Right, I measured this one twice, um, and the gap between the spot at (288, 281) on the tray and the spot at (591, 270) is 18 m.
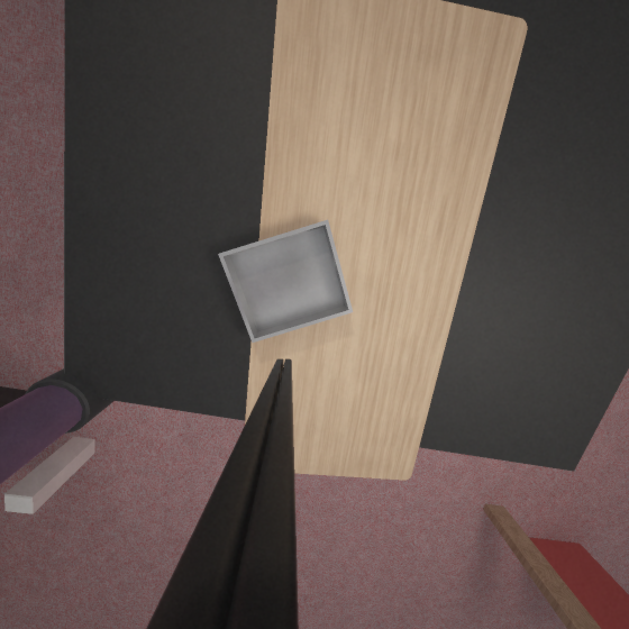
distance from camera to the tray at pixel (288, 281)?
About 14.6 inches
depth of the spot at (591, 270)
About 15.6 inches
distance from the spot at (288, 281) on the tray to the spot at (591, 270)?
I think there's been a mix-up: it looks like 18 inches, not 18 m.
